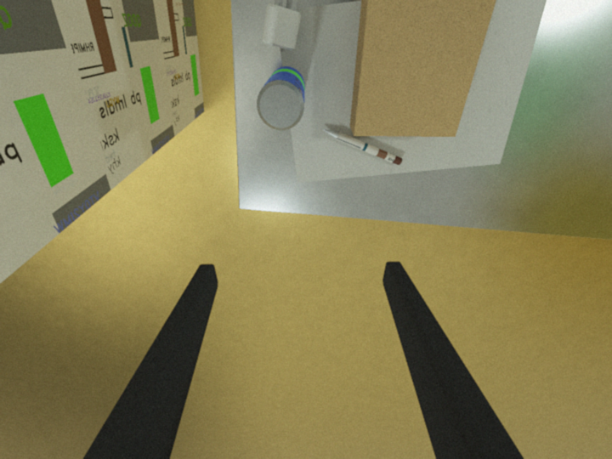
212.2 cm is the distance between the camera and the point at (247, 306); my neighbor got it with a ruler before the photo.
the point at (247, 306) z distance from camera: 212.2 cm.
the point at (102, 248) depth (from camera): 182.2 cm.
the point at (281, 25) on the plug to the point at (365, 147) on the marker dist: 24.9 cm.
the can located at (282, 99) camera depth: 38.7 cm.
